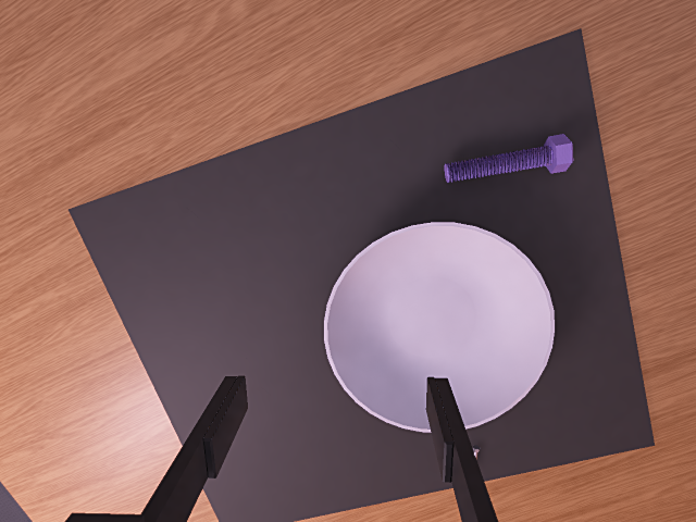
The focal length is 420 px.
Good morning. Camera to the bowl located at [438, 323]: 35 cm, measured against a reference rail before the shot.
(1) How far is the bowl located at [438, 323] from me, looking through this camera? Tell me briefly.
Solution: According to the information above, 35 cm.
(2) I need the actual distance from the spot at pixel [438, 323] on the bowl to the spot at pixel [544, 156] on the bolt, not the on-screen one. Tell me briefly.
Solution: I get 15.1 cm.
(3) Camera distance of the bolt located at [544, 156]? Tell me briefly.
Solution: 29.7 cm.
